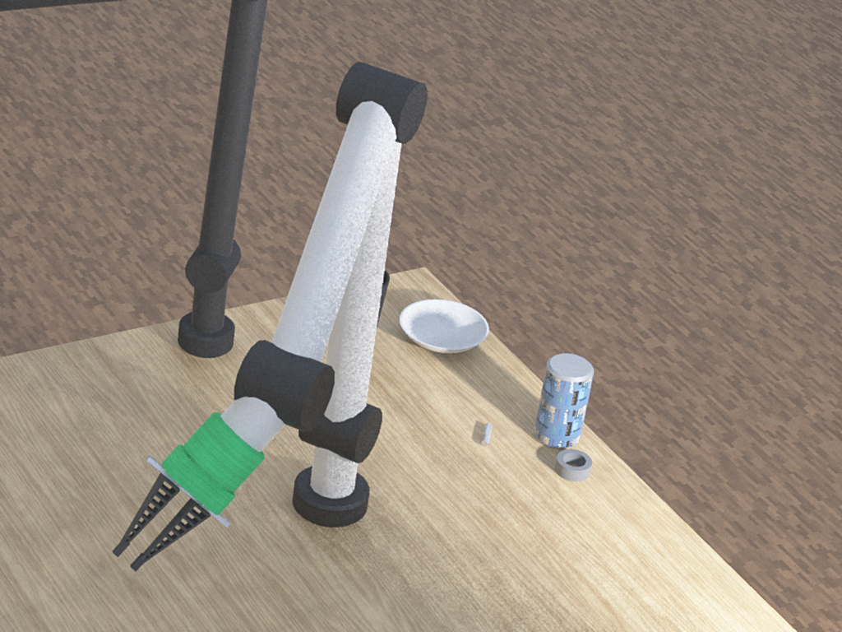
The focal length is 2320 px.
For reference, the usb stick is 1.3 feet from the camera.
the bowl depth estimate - 11.3 feet
